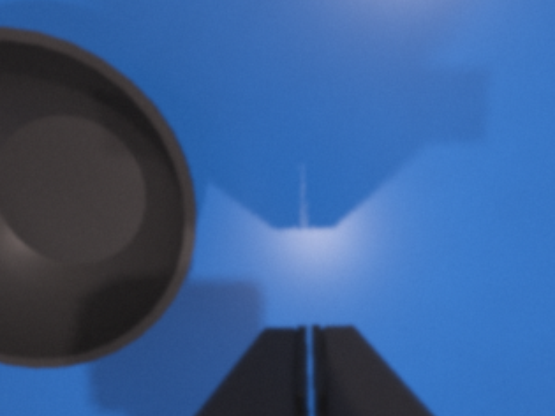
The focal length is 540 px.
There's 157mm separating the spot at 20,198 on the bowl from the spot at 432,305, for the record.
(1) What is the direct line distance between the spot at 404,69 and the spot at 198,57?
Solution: 71mm
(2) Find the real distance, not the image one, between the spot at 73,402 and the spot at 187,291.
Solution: 68mm
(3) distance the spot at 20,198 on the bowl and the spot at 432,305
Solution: 157mm
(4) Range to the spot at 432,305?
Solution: 203mm
